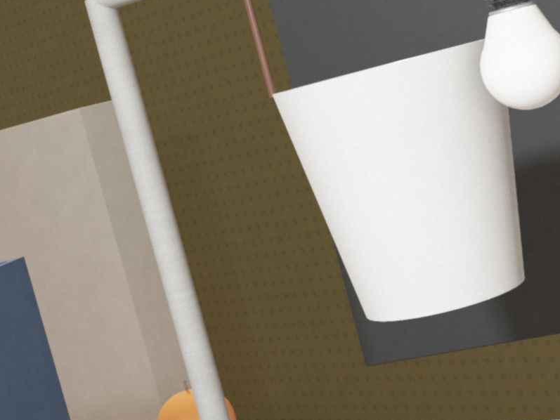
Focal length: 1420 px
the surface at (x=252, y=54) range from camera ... 433.5 centimetres
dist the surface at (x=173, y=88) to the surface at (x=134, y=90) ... 411.3 centimetres
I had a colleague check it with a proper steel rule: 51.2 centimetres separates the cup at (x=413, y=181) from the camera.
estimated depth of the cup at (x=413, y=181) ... 51.2 centimetres
